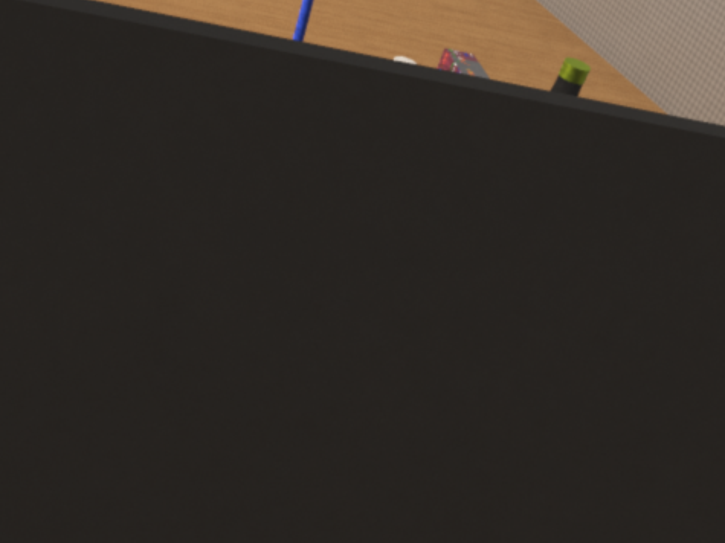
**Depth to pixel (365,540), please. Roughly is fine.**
39in

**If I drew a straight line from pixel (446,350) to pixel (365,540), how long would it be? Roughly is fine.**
7in

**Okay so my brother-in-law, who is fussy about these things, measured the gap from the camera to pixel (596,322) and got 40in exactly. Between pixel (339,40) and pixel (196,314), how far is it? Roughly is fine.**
159in

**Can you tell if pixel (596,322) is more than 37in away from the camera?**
yes

